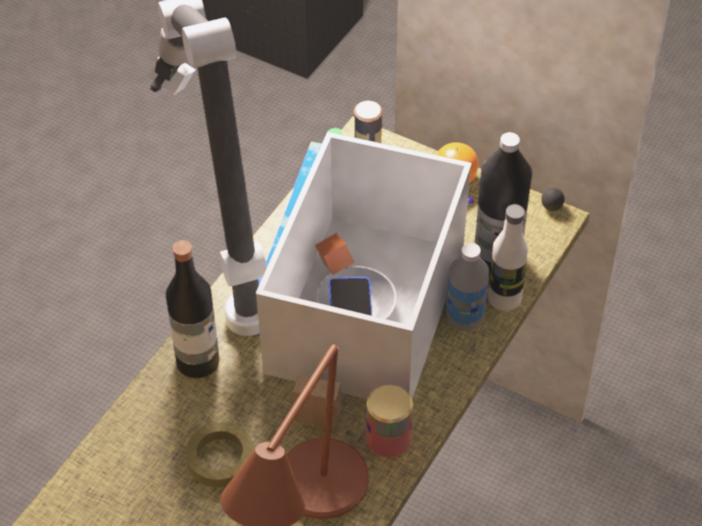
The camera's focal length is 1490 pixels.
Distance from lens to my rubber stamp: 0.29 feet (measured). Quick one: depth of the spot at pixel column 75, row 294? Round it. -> Somewhere near 13 feet.
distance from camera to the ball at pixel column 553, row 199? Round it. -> Its depth is about 9 feet.
